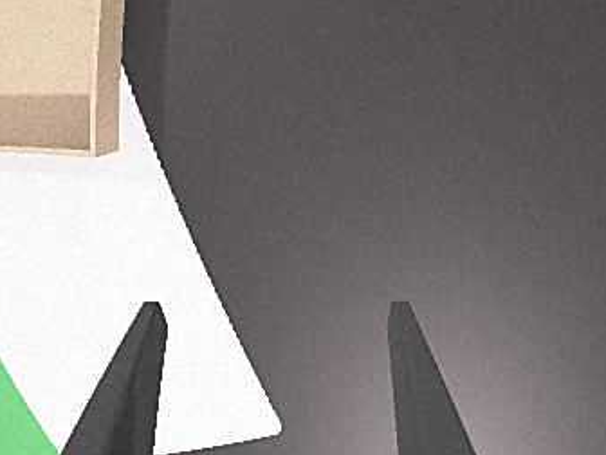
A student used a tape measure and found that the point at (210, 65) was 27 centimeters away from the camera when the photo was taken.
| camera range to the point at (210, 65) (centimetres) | 27 |
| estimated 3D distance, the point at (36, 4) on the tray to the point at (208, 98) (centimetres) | 14 |
